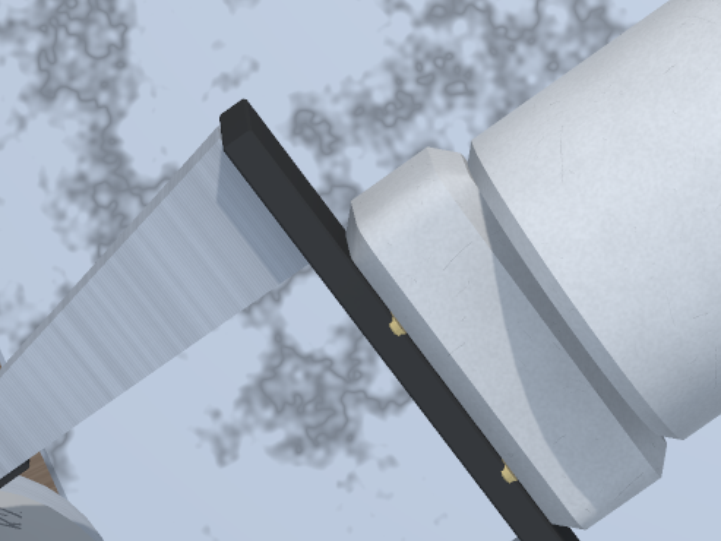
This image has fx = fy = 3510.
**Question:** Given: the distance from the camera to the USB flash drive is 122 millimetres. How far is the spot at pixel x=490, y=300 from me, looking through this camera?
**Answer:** 608 millimetres

